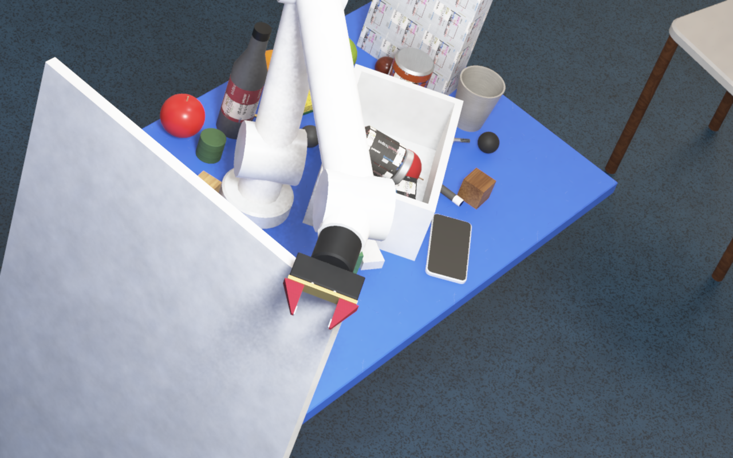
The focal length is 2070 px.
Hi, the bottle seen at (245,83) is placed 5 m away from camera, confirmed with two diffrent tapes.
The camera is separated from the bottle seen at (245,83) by 5 m.
